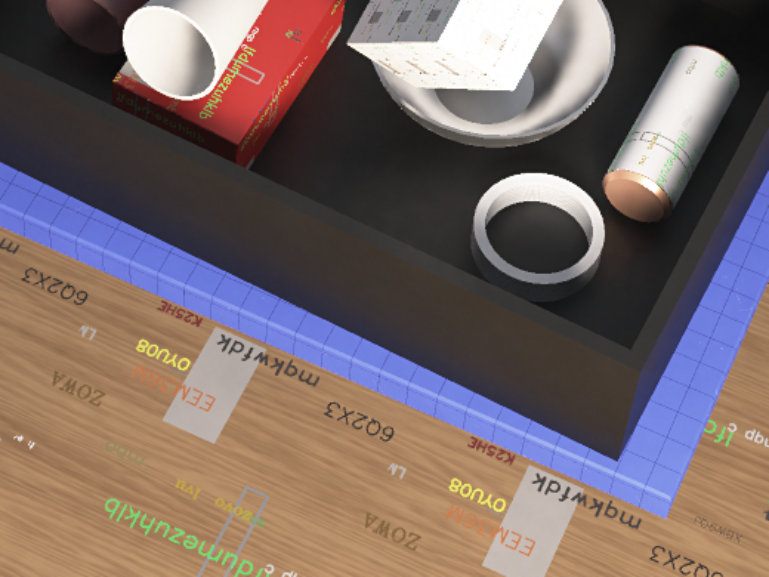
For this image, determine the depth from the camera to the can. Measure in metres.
About 1.98 meters.
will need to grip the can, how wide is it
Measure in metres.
Approximately 0.05 meters.
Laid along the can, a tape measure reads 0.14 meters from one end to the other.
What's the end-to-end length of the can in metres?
It's 0.14 meters, as stated.
